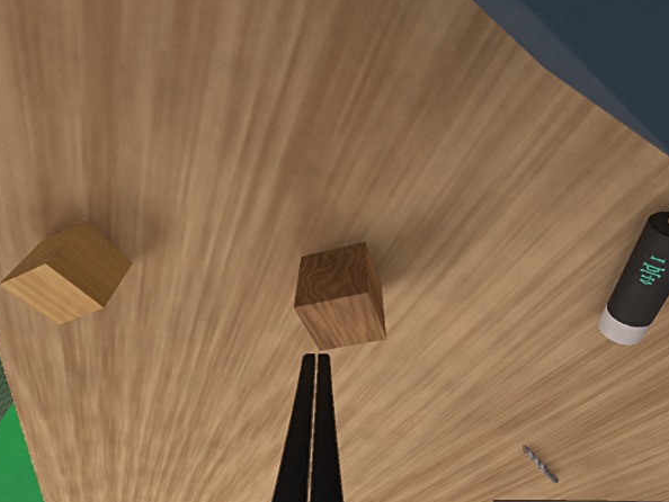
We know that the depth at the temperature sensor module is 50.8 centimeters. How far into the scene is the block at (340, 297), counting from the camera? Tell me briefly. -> The depth of the block at (340, 297) is 14.2 centimeters.
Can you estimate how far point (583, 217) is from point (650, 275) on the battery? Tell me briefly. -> The distance from point (650, 275) on the battery to point (583, 217) is 3.5 centimeters.
